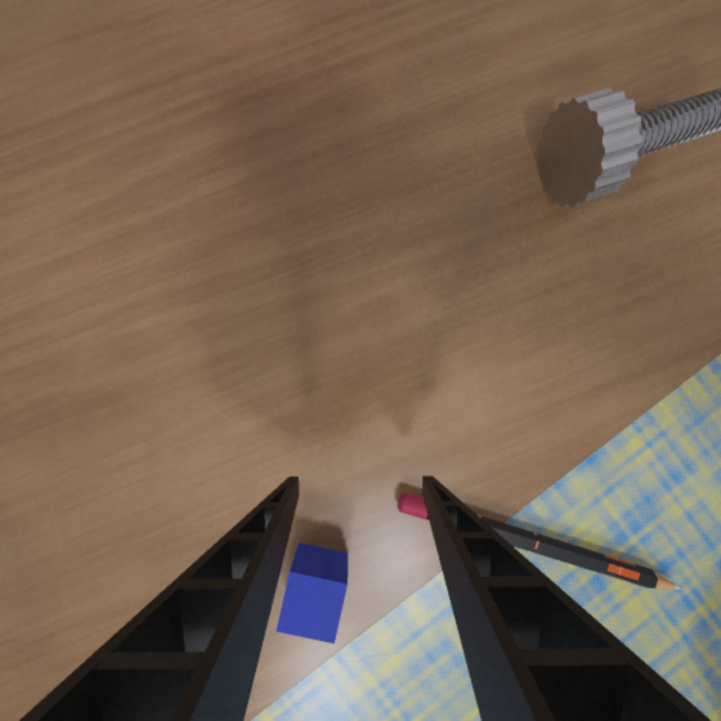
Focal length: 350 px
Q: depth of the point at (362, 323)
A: 15.4 cm
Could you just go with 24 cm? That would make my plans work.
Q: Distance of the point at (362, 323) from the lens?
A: 15.4 cm
